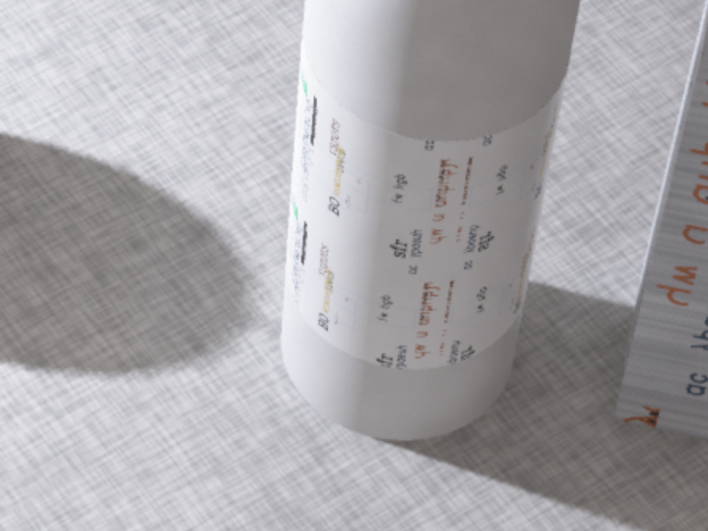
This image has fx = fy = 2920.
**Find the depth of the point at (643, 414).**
about 93 centimeters

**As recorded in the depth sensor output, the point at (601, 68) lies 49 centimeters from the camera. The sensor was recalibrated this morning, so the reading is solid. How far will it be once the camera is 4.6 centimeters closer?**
44.4 centimeters

